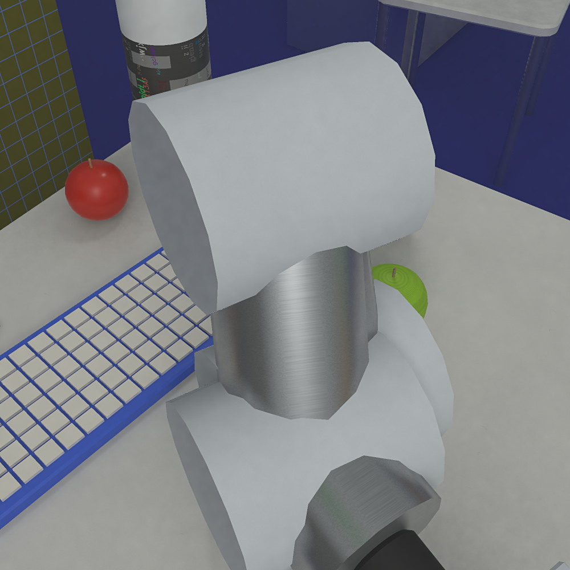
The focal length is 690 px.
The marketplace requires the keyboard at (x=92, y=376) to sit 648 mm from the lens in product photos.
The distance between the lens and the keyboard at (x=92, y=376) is 578 mm.
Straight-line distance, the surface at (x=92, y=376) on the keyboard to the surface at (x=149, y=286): 106 mm.
